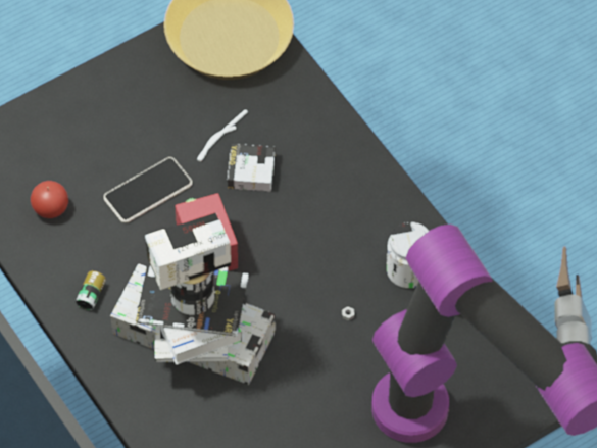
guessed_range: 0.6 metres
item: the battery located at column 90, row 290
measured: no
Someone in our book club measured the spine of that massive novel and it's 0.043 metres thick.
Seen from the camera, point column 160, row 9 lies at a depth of 6.1 metres.
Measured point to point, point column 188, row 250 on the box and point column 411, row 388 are 0.4 metres apart.
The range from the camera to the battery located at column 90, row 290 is 4.7 metres.
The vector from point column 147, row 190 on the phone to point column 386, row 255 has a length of 0.4 metres.
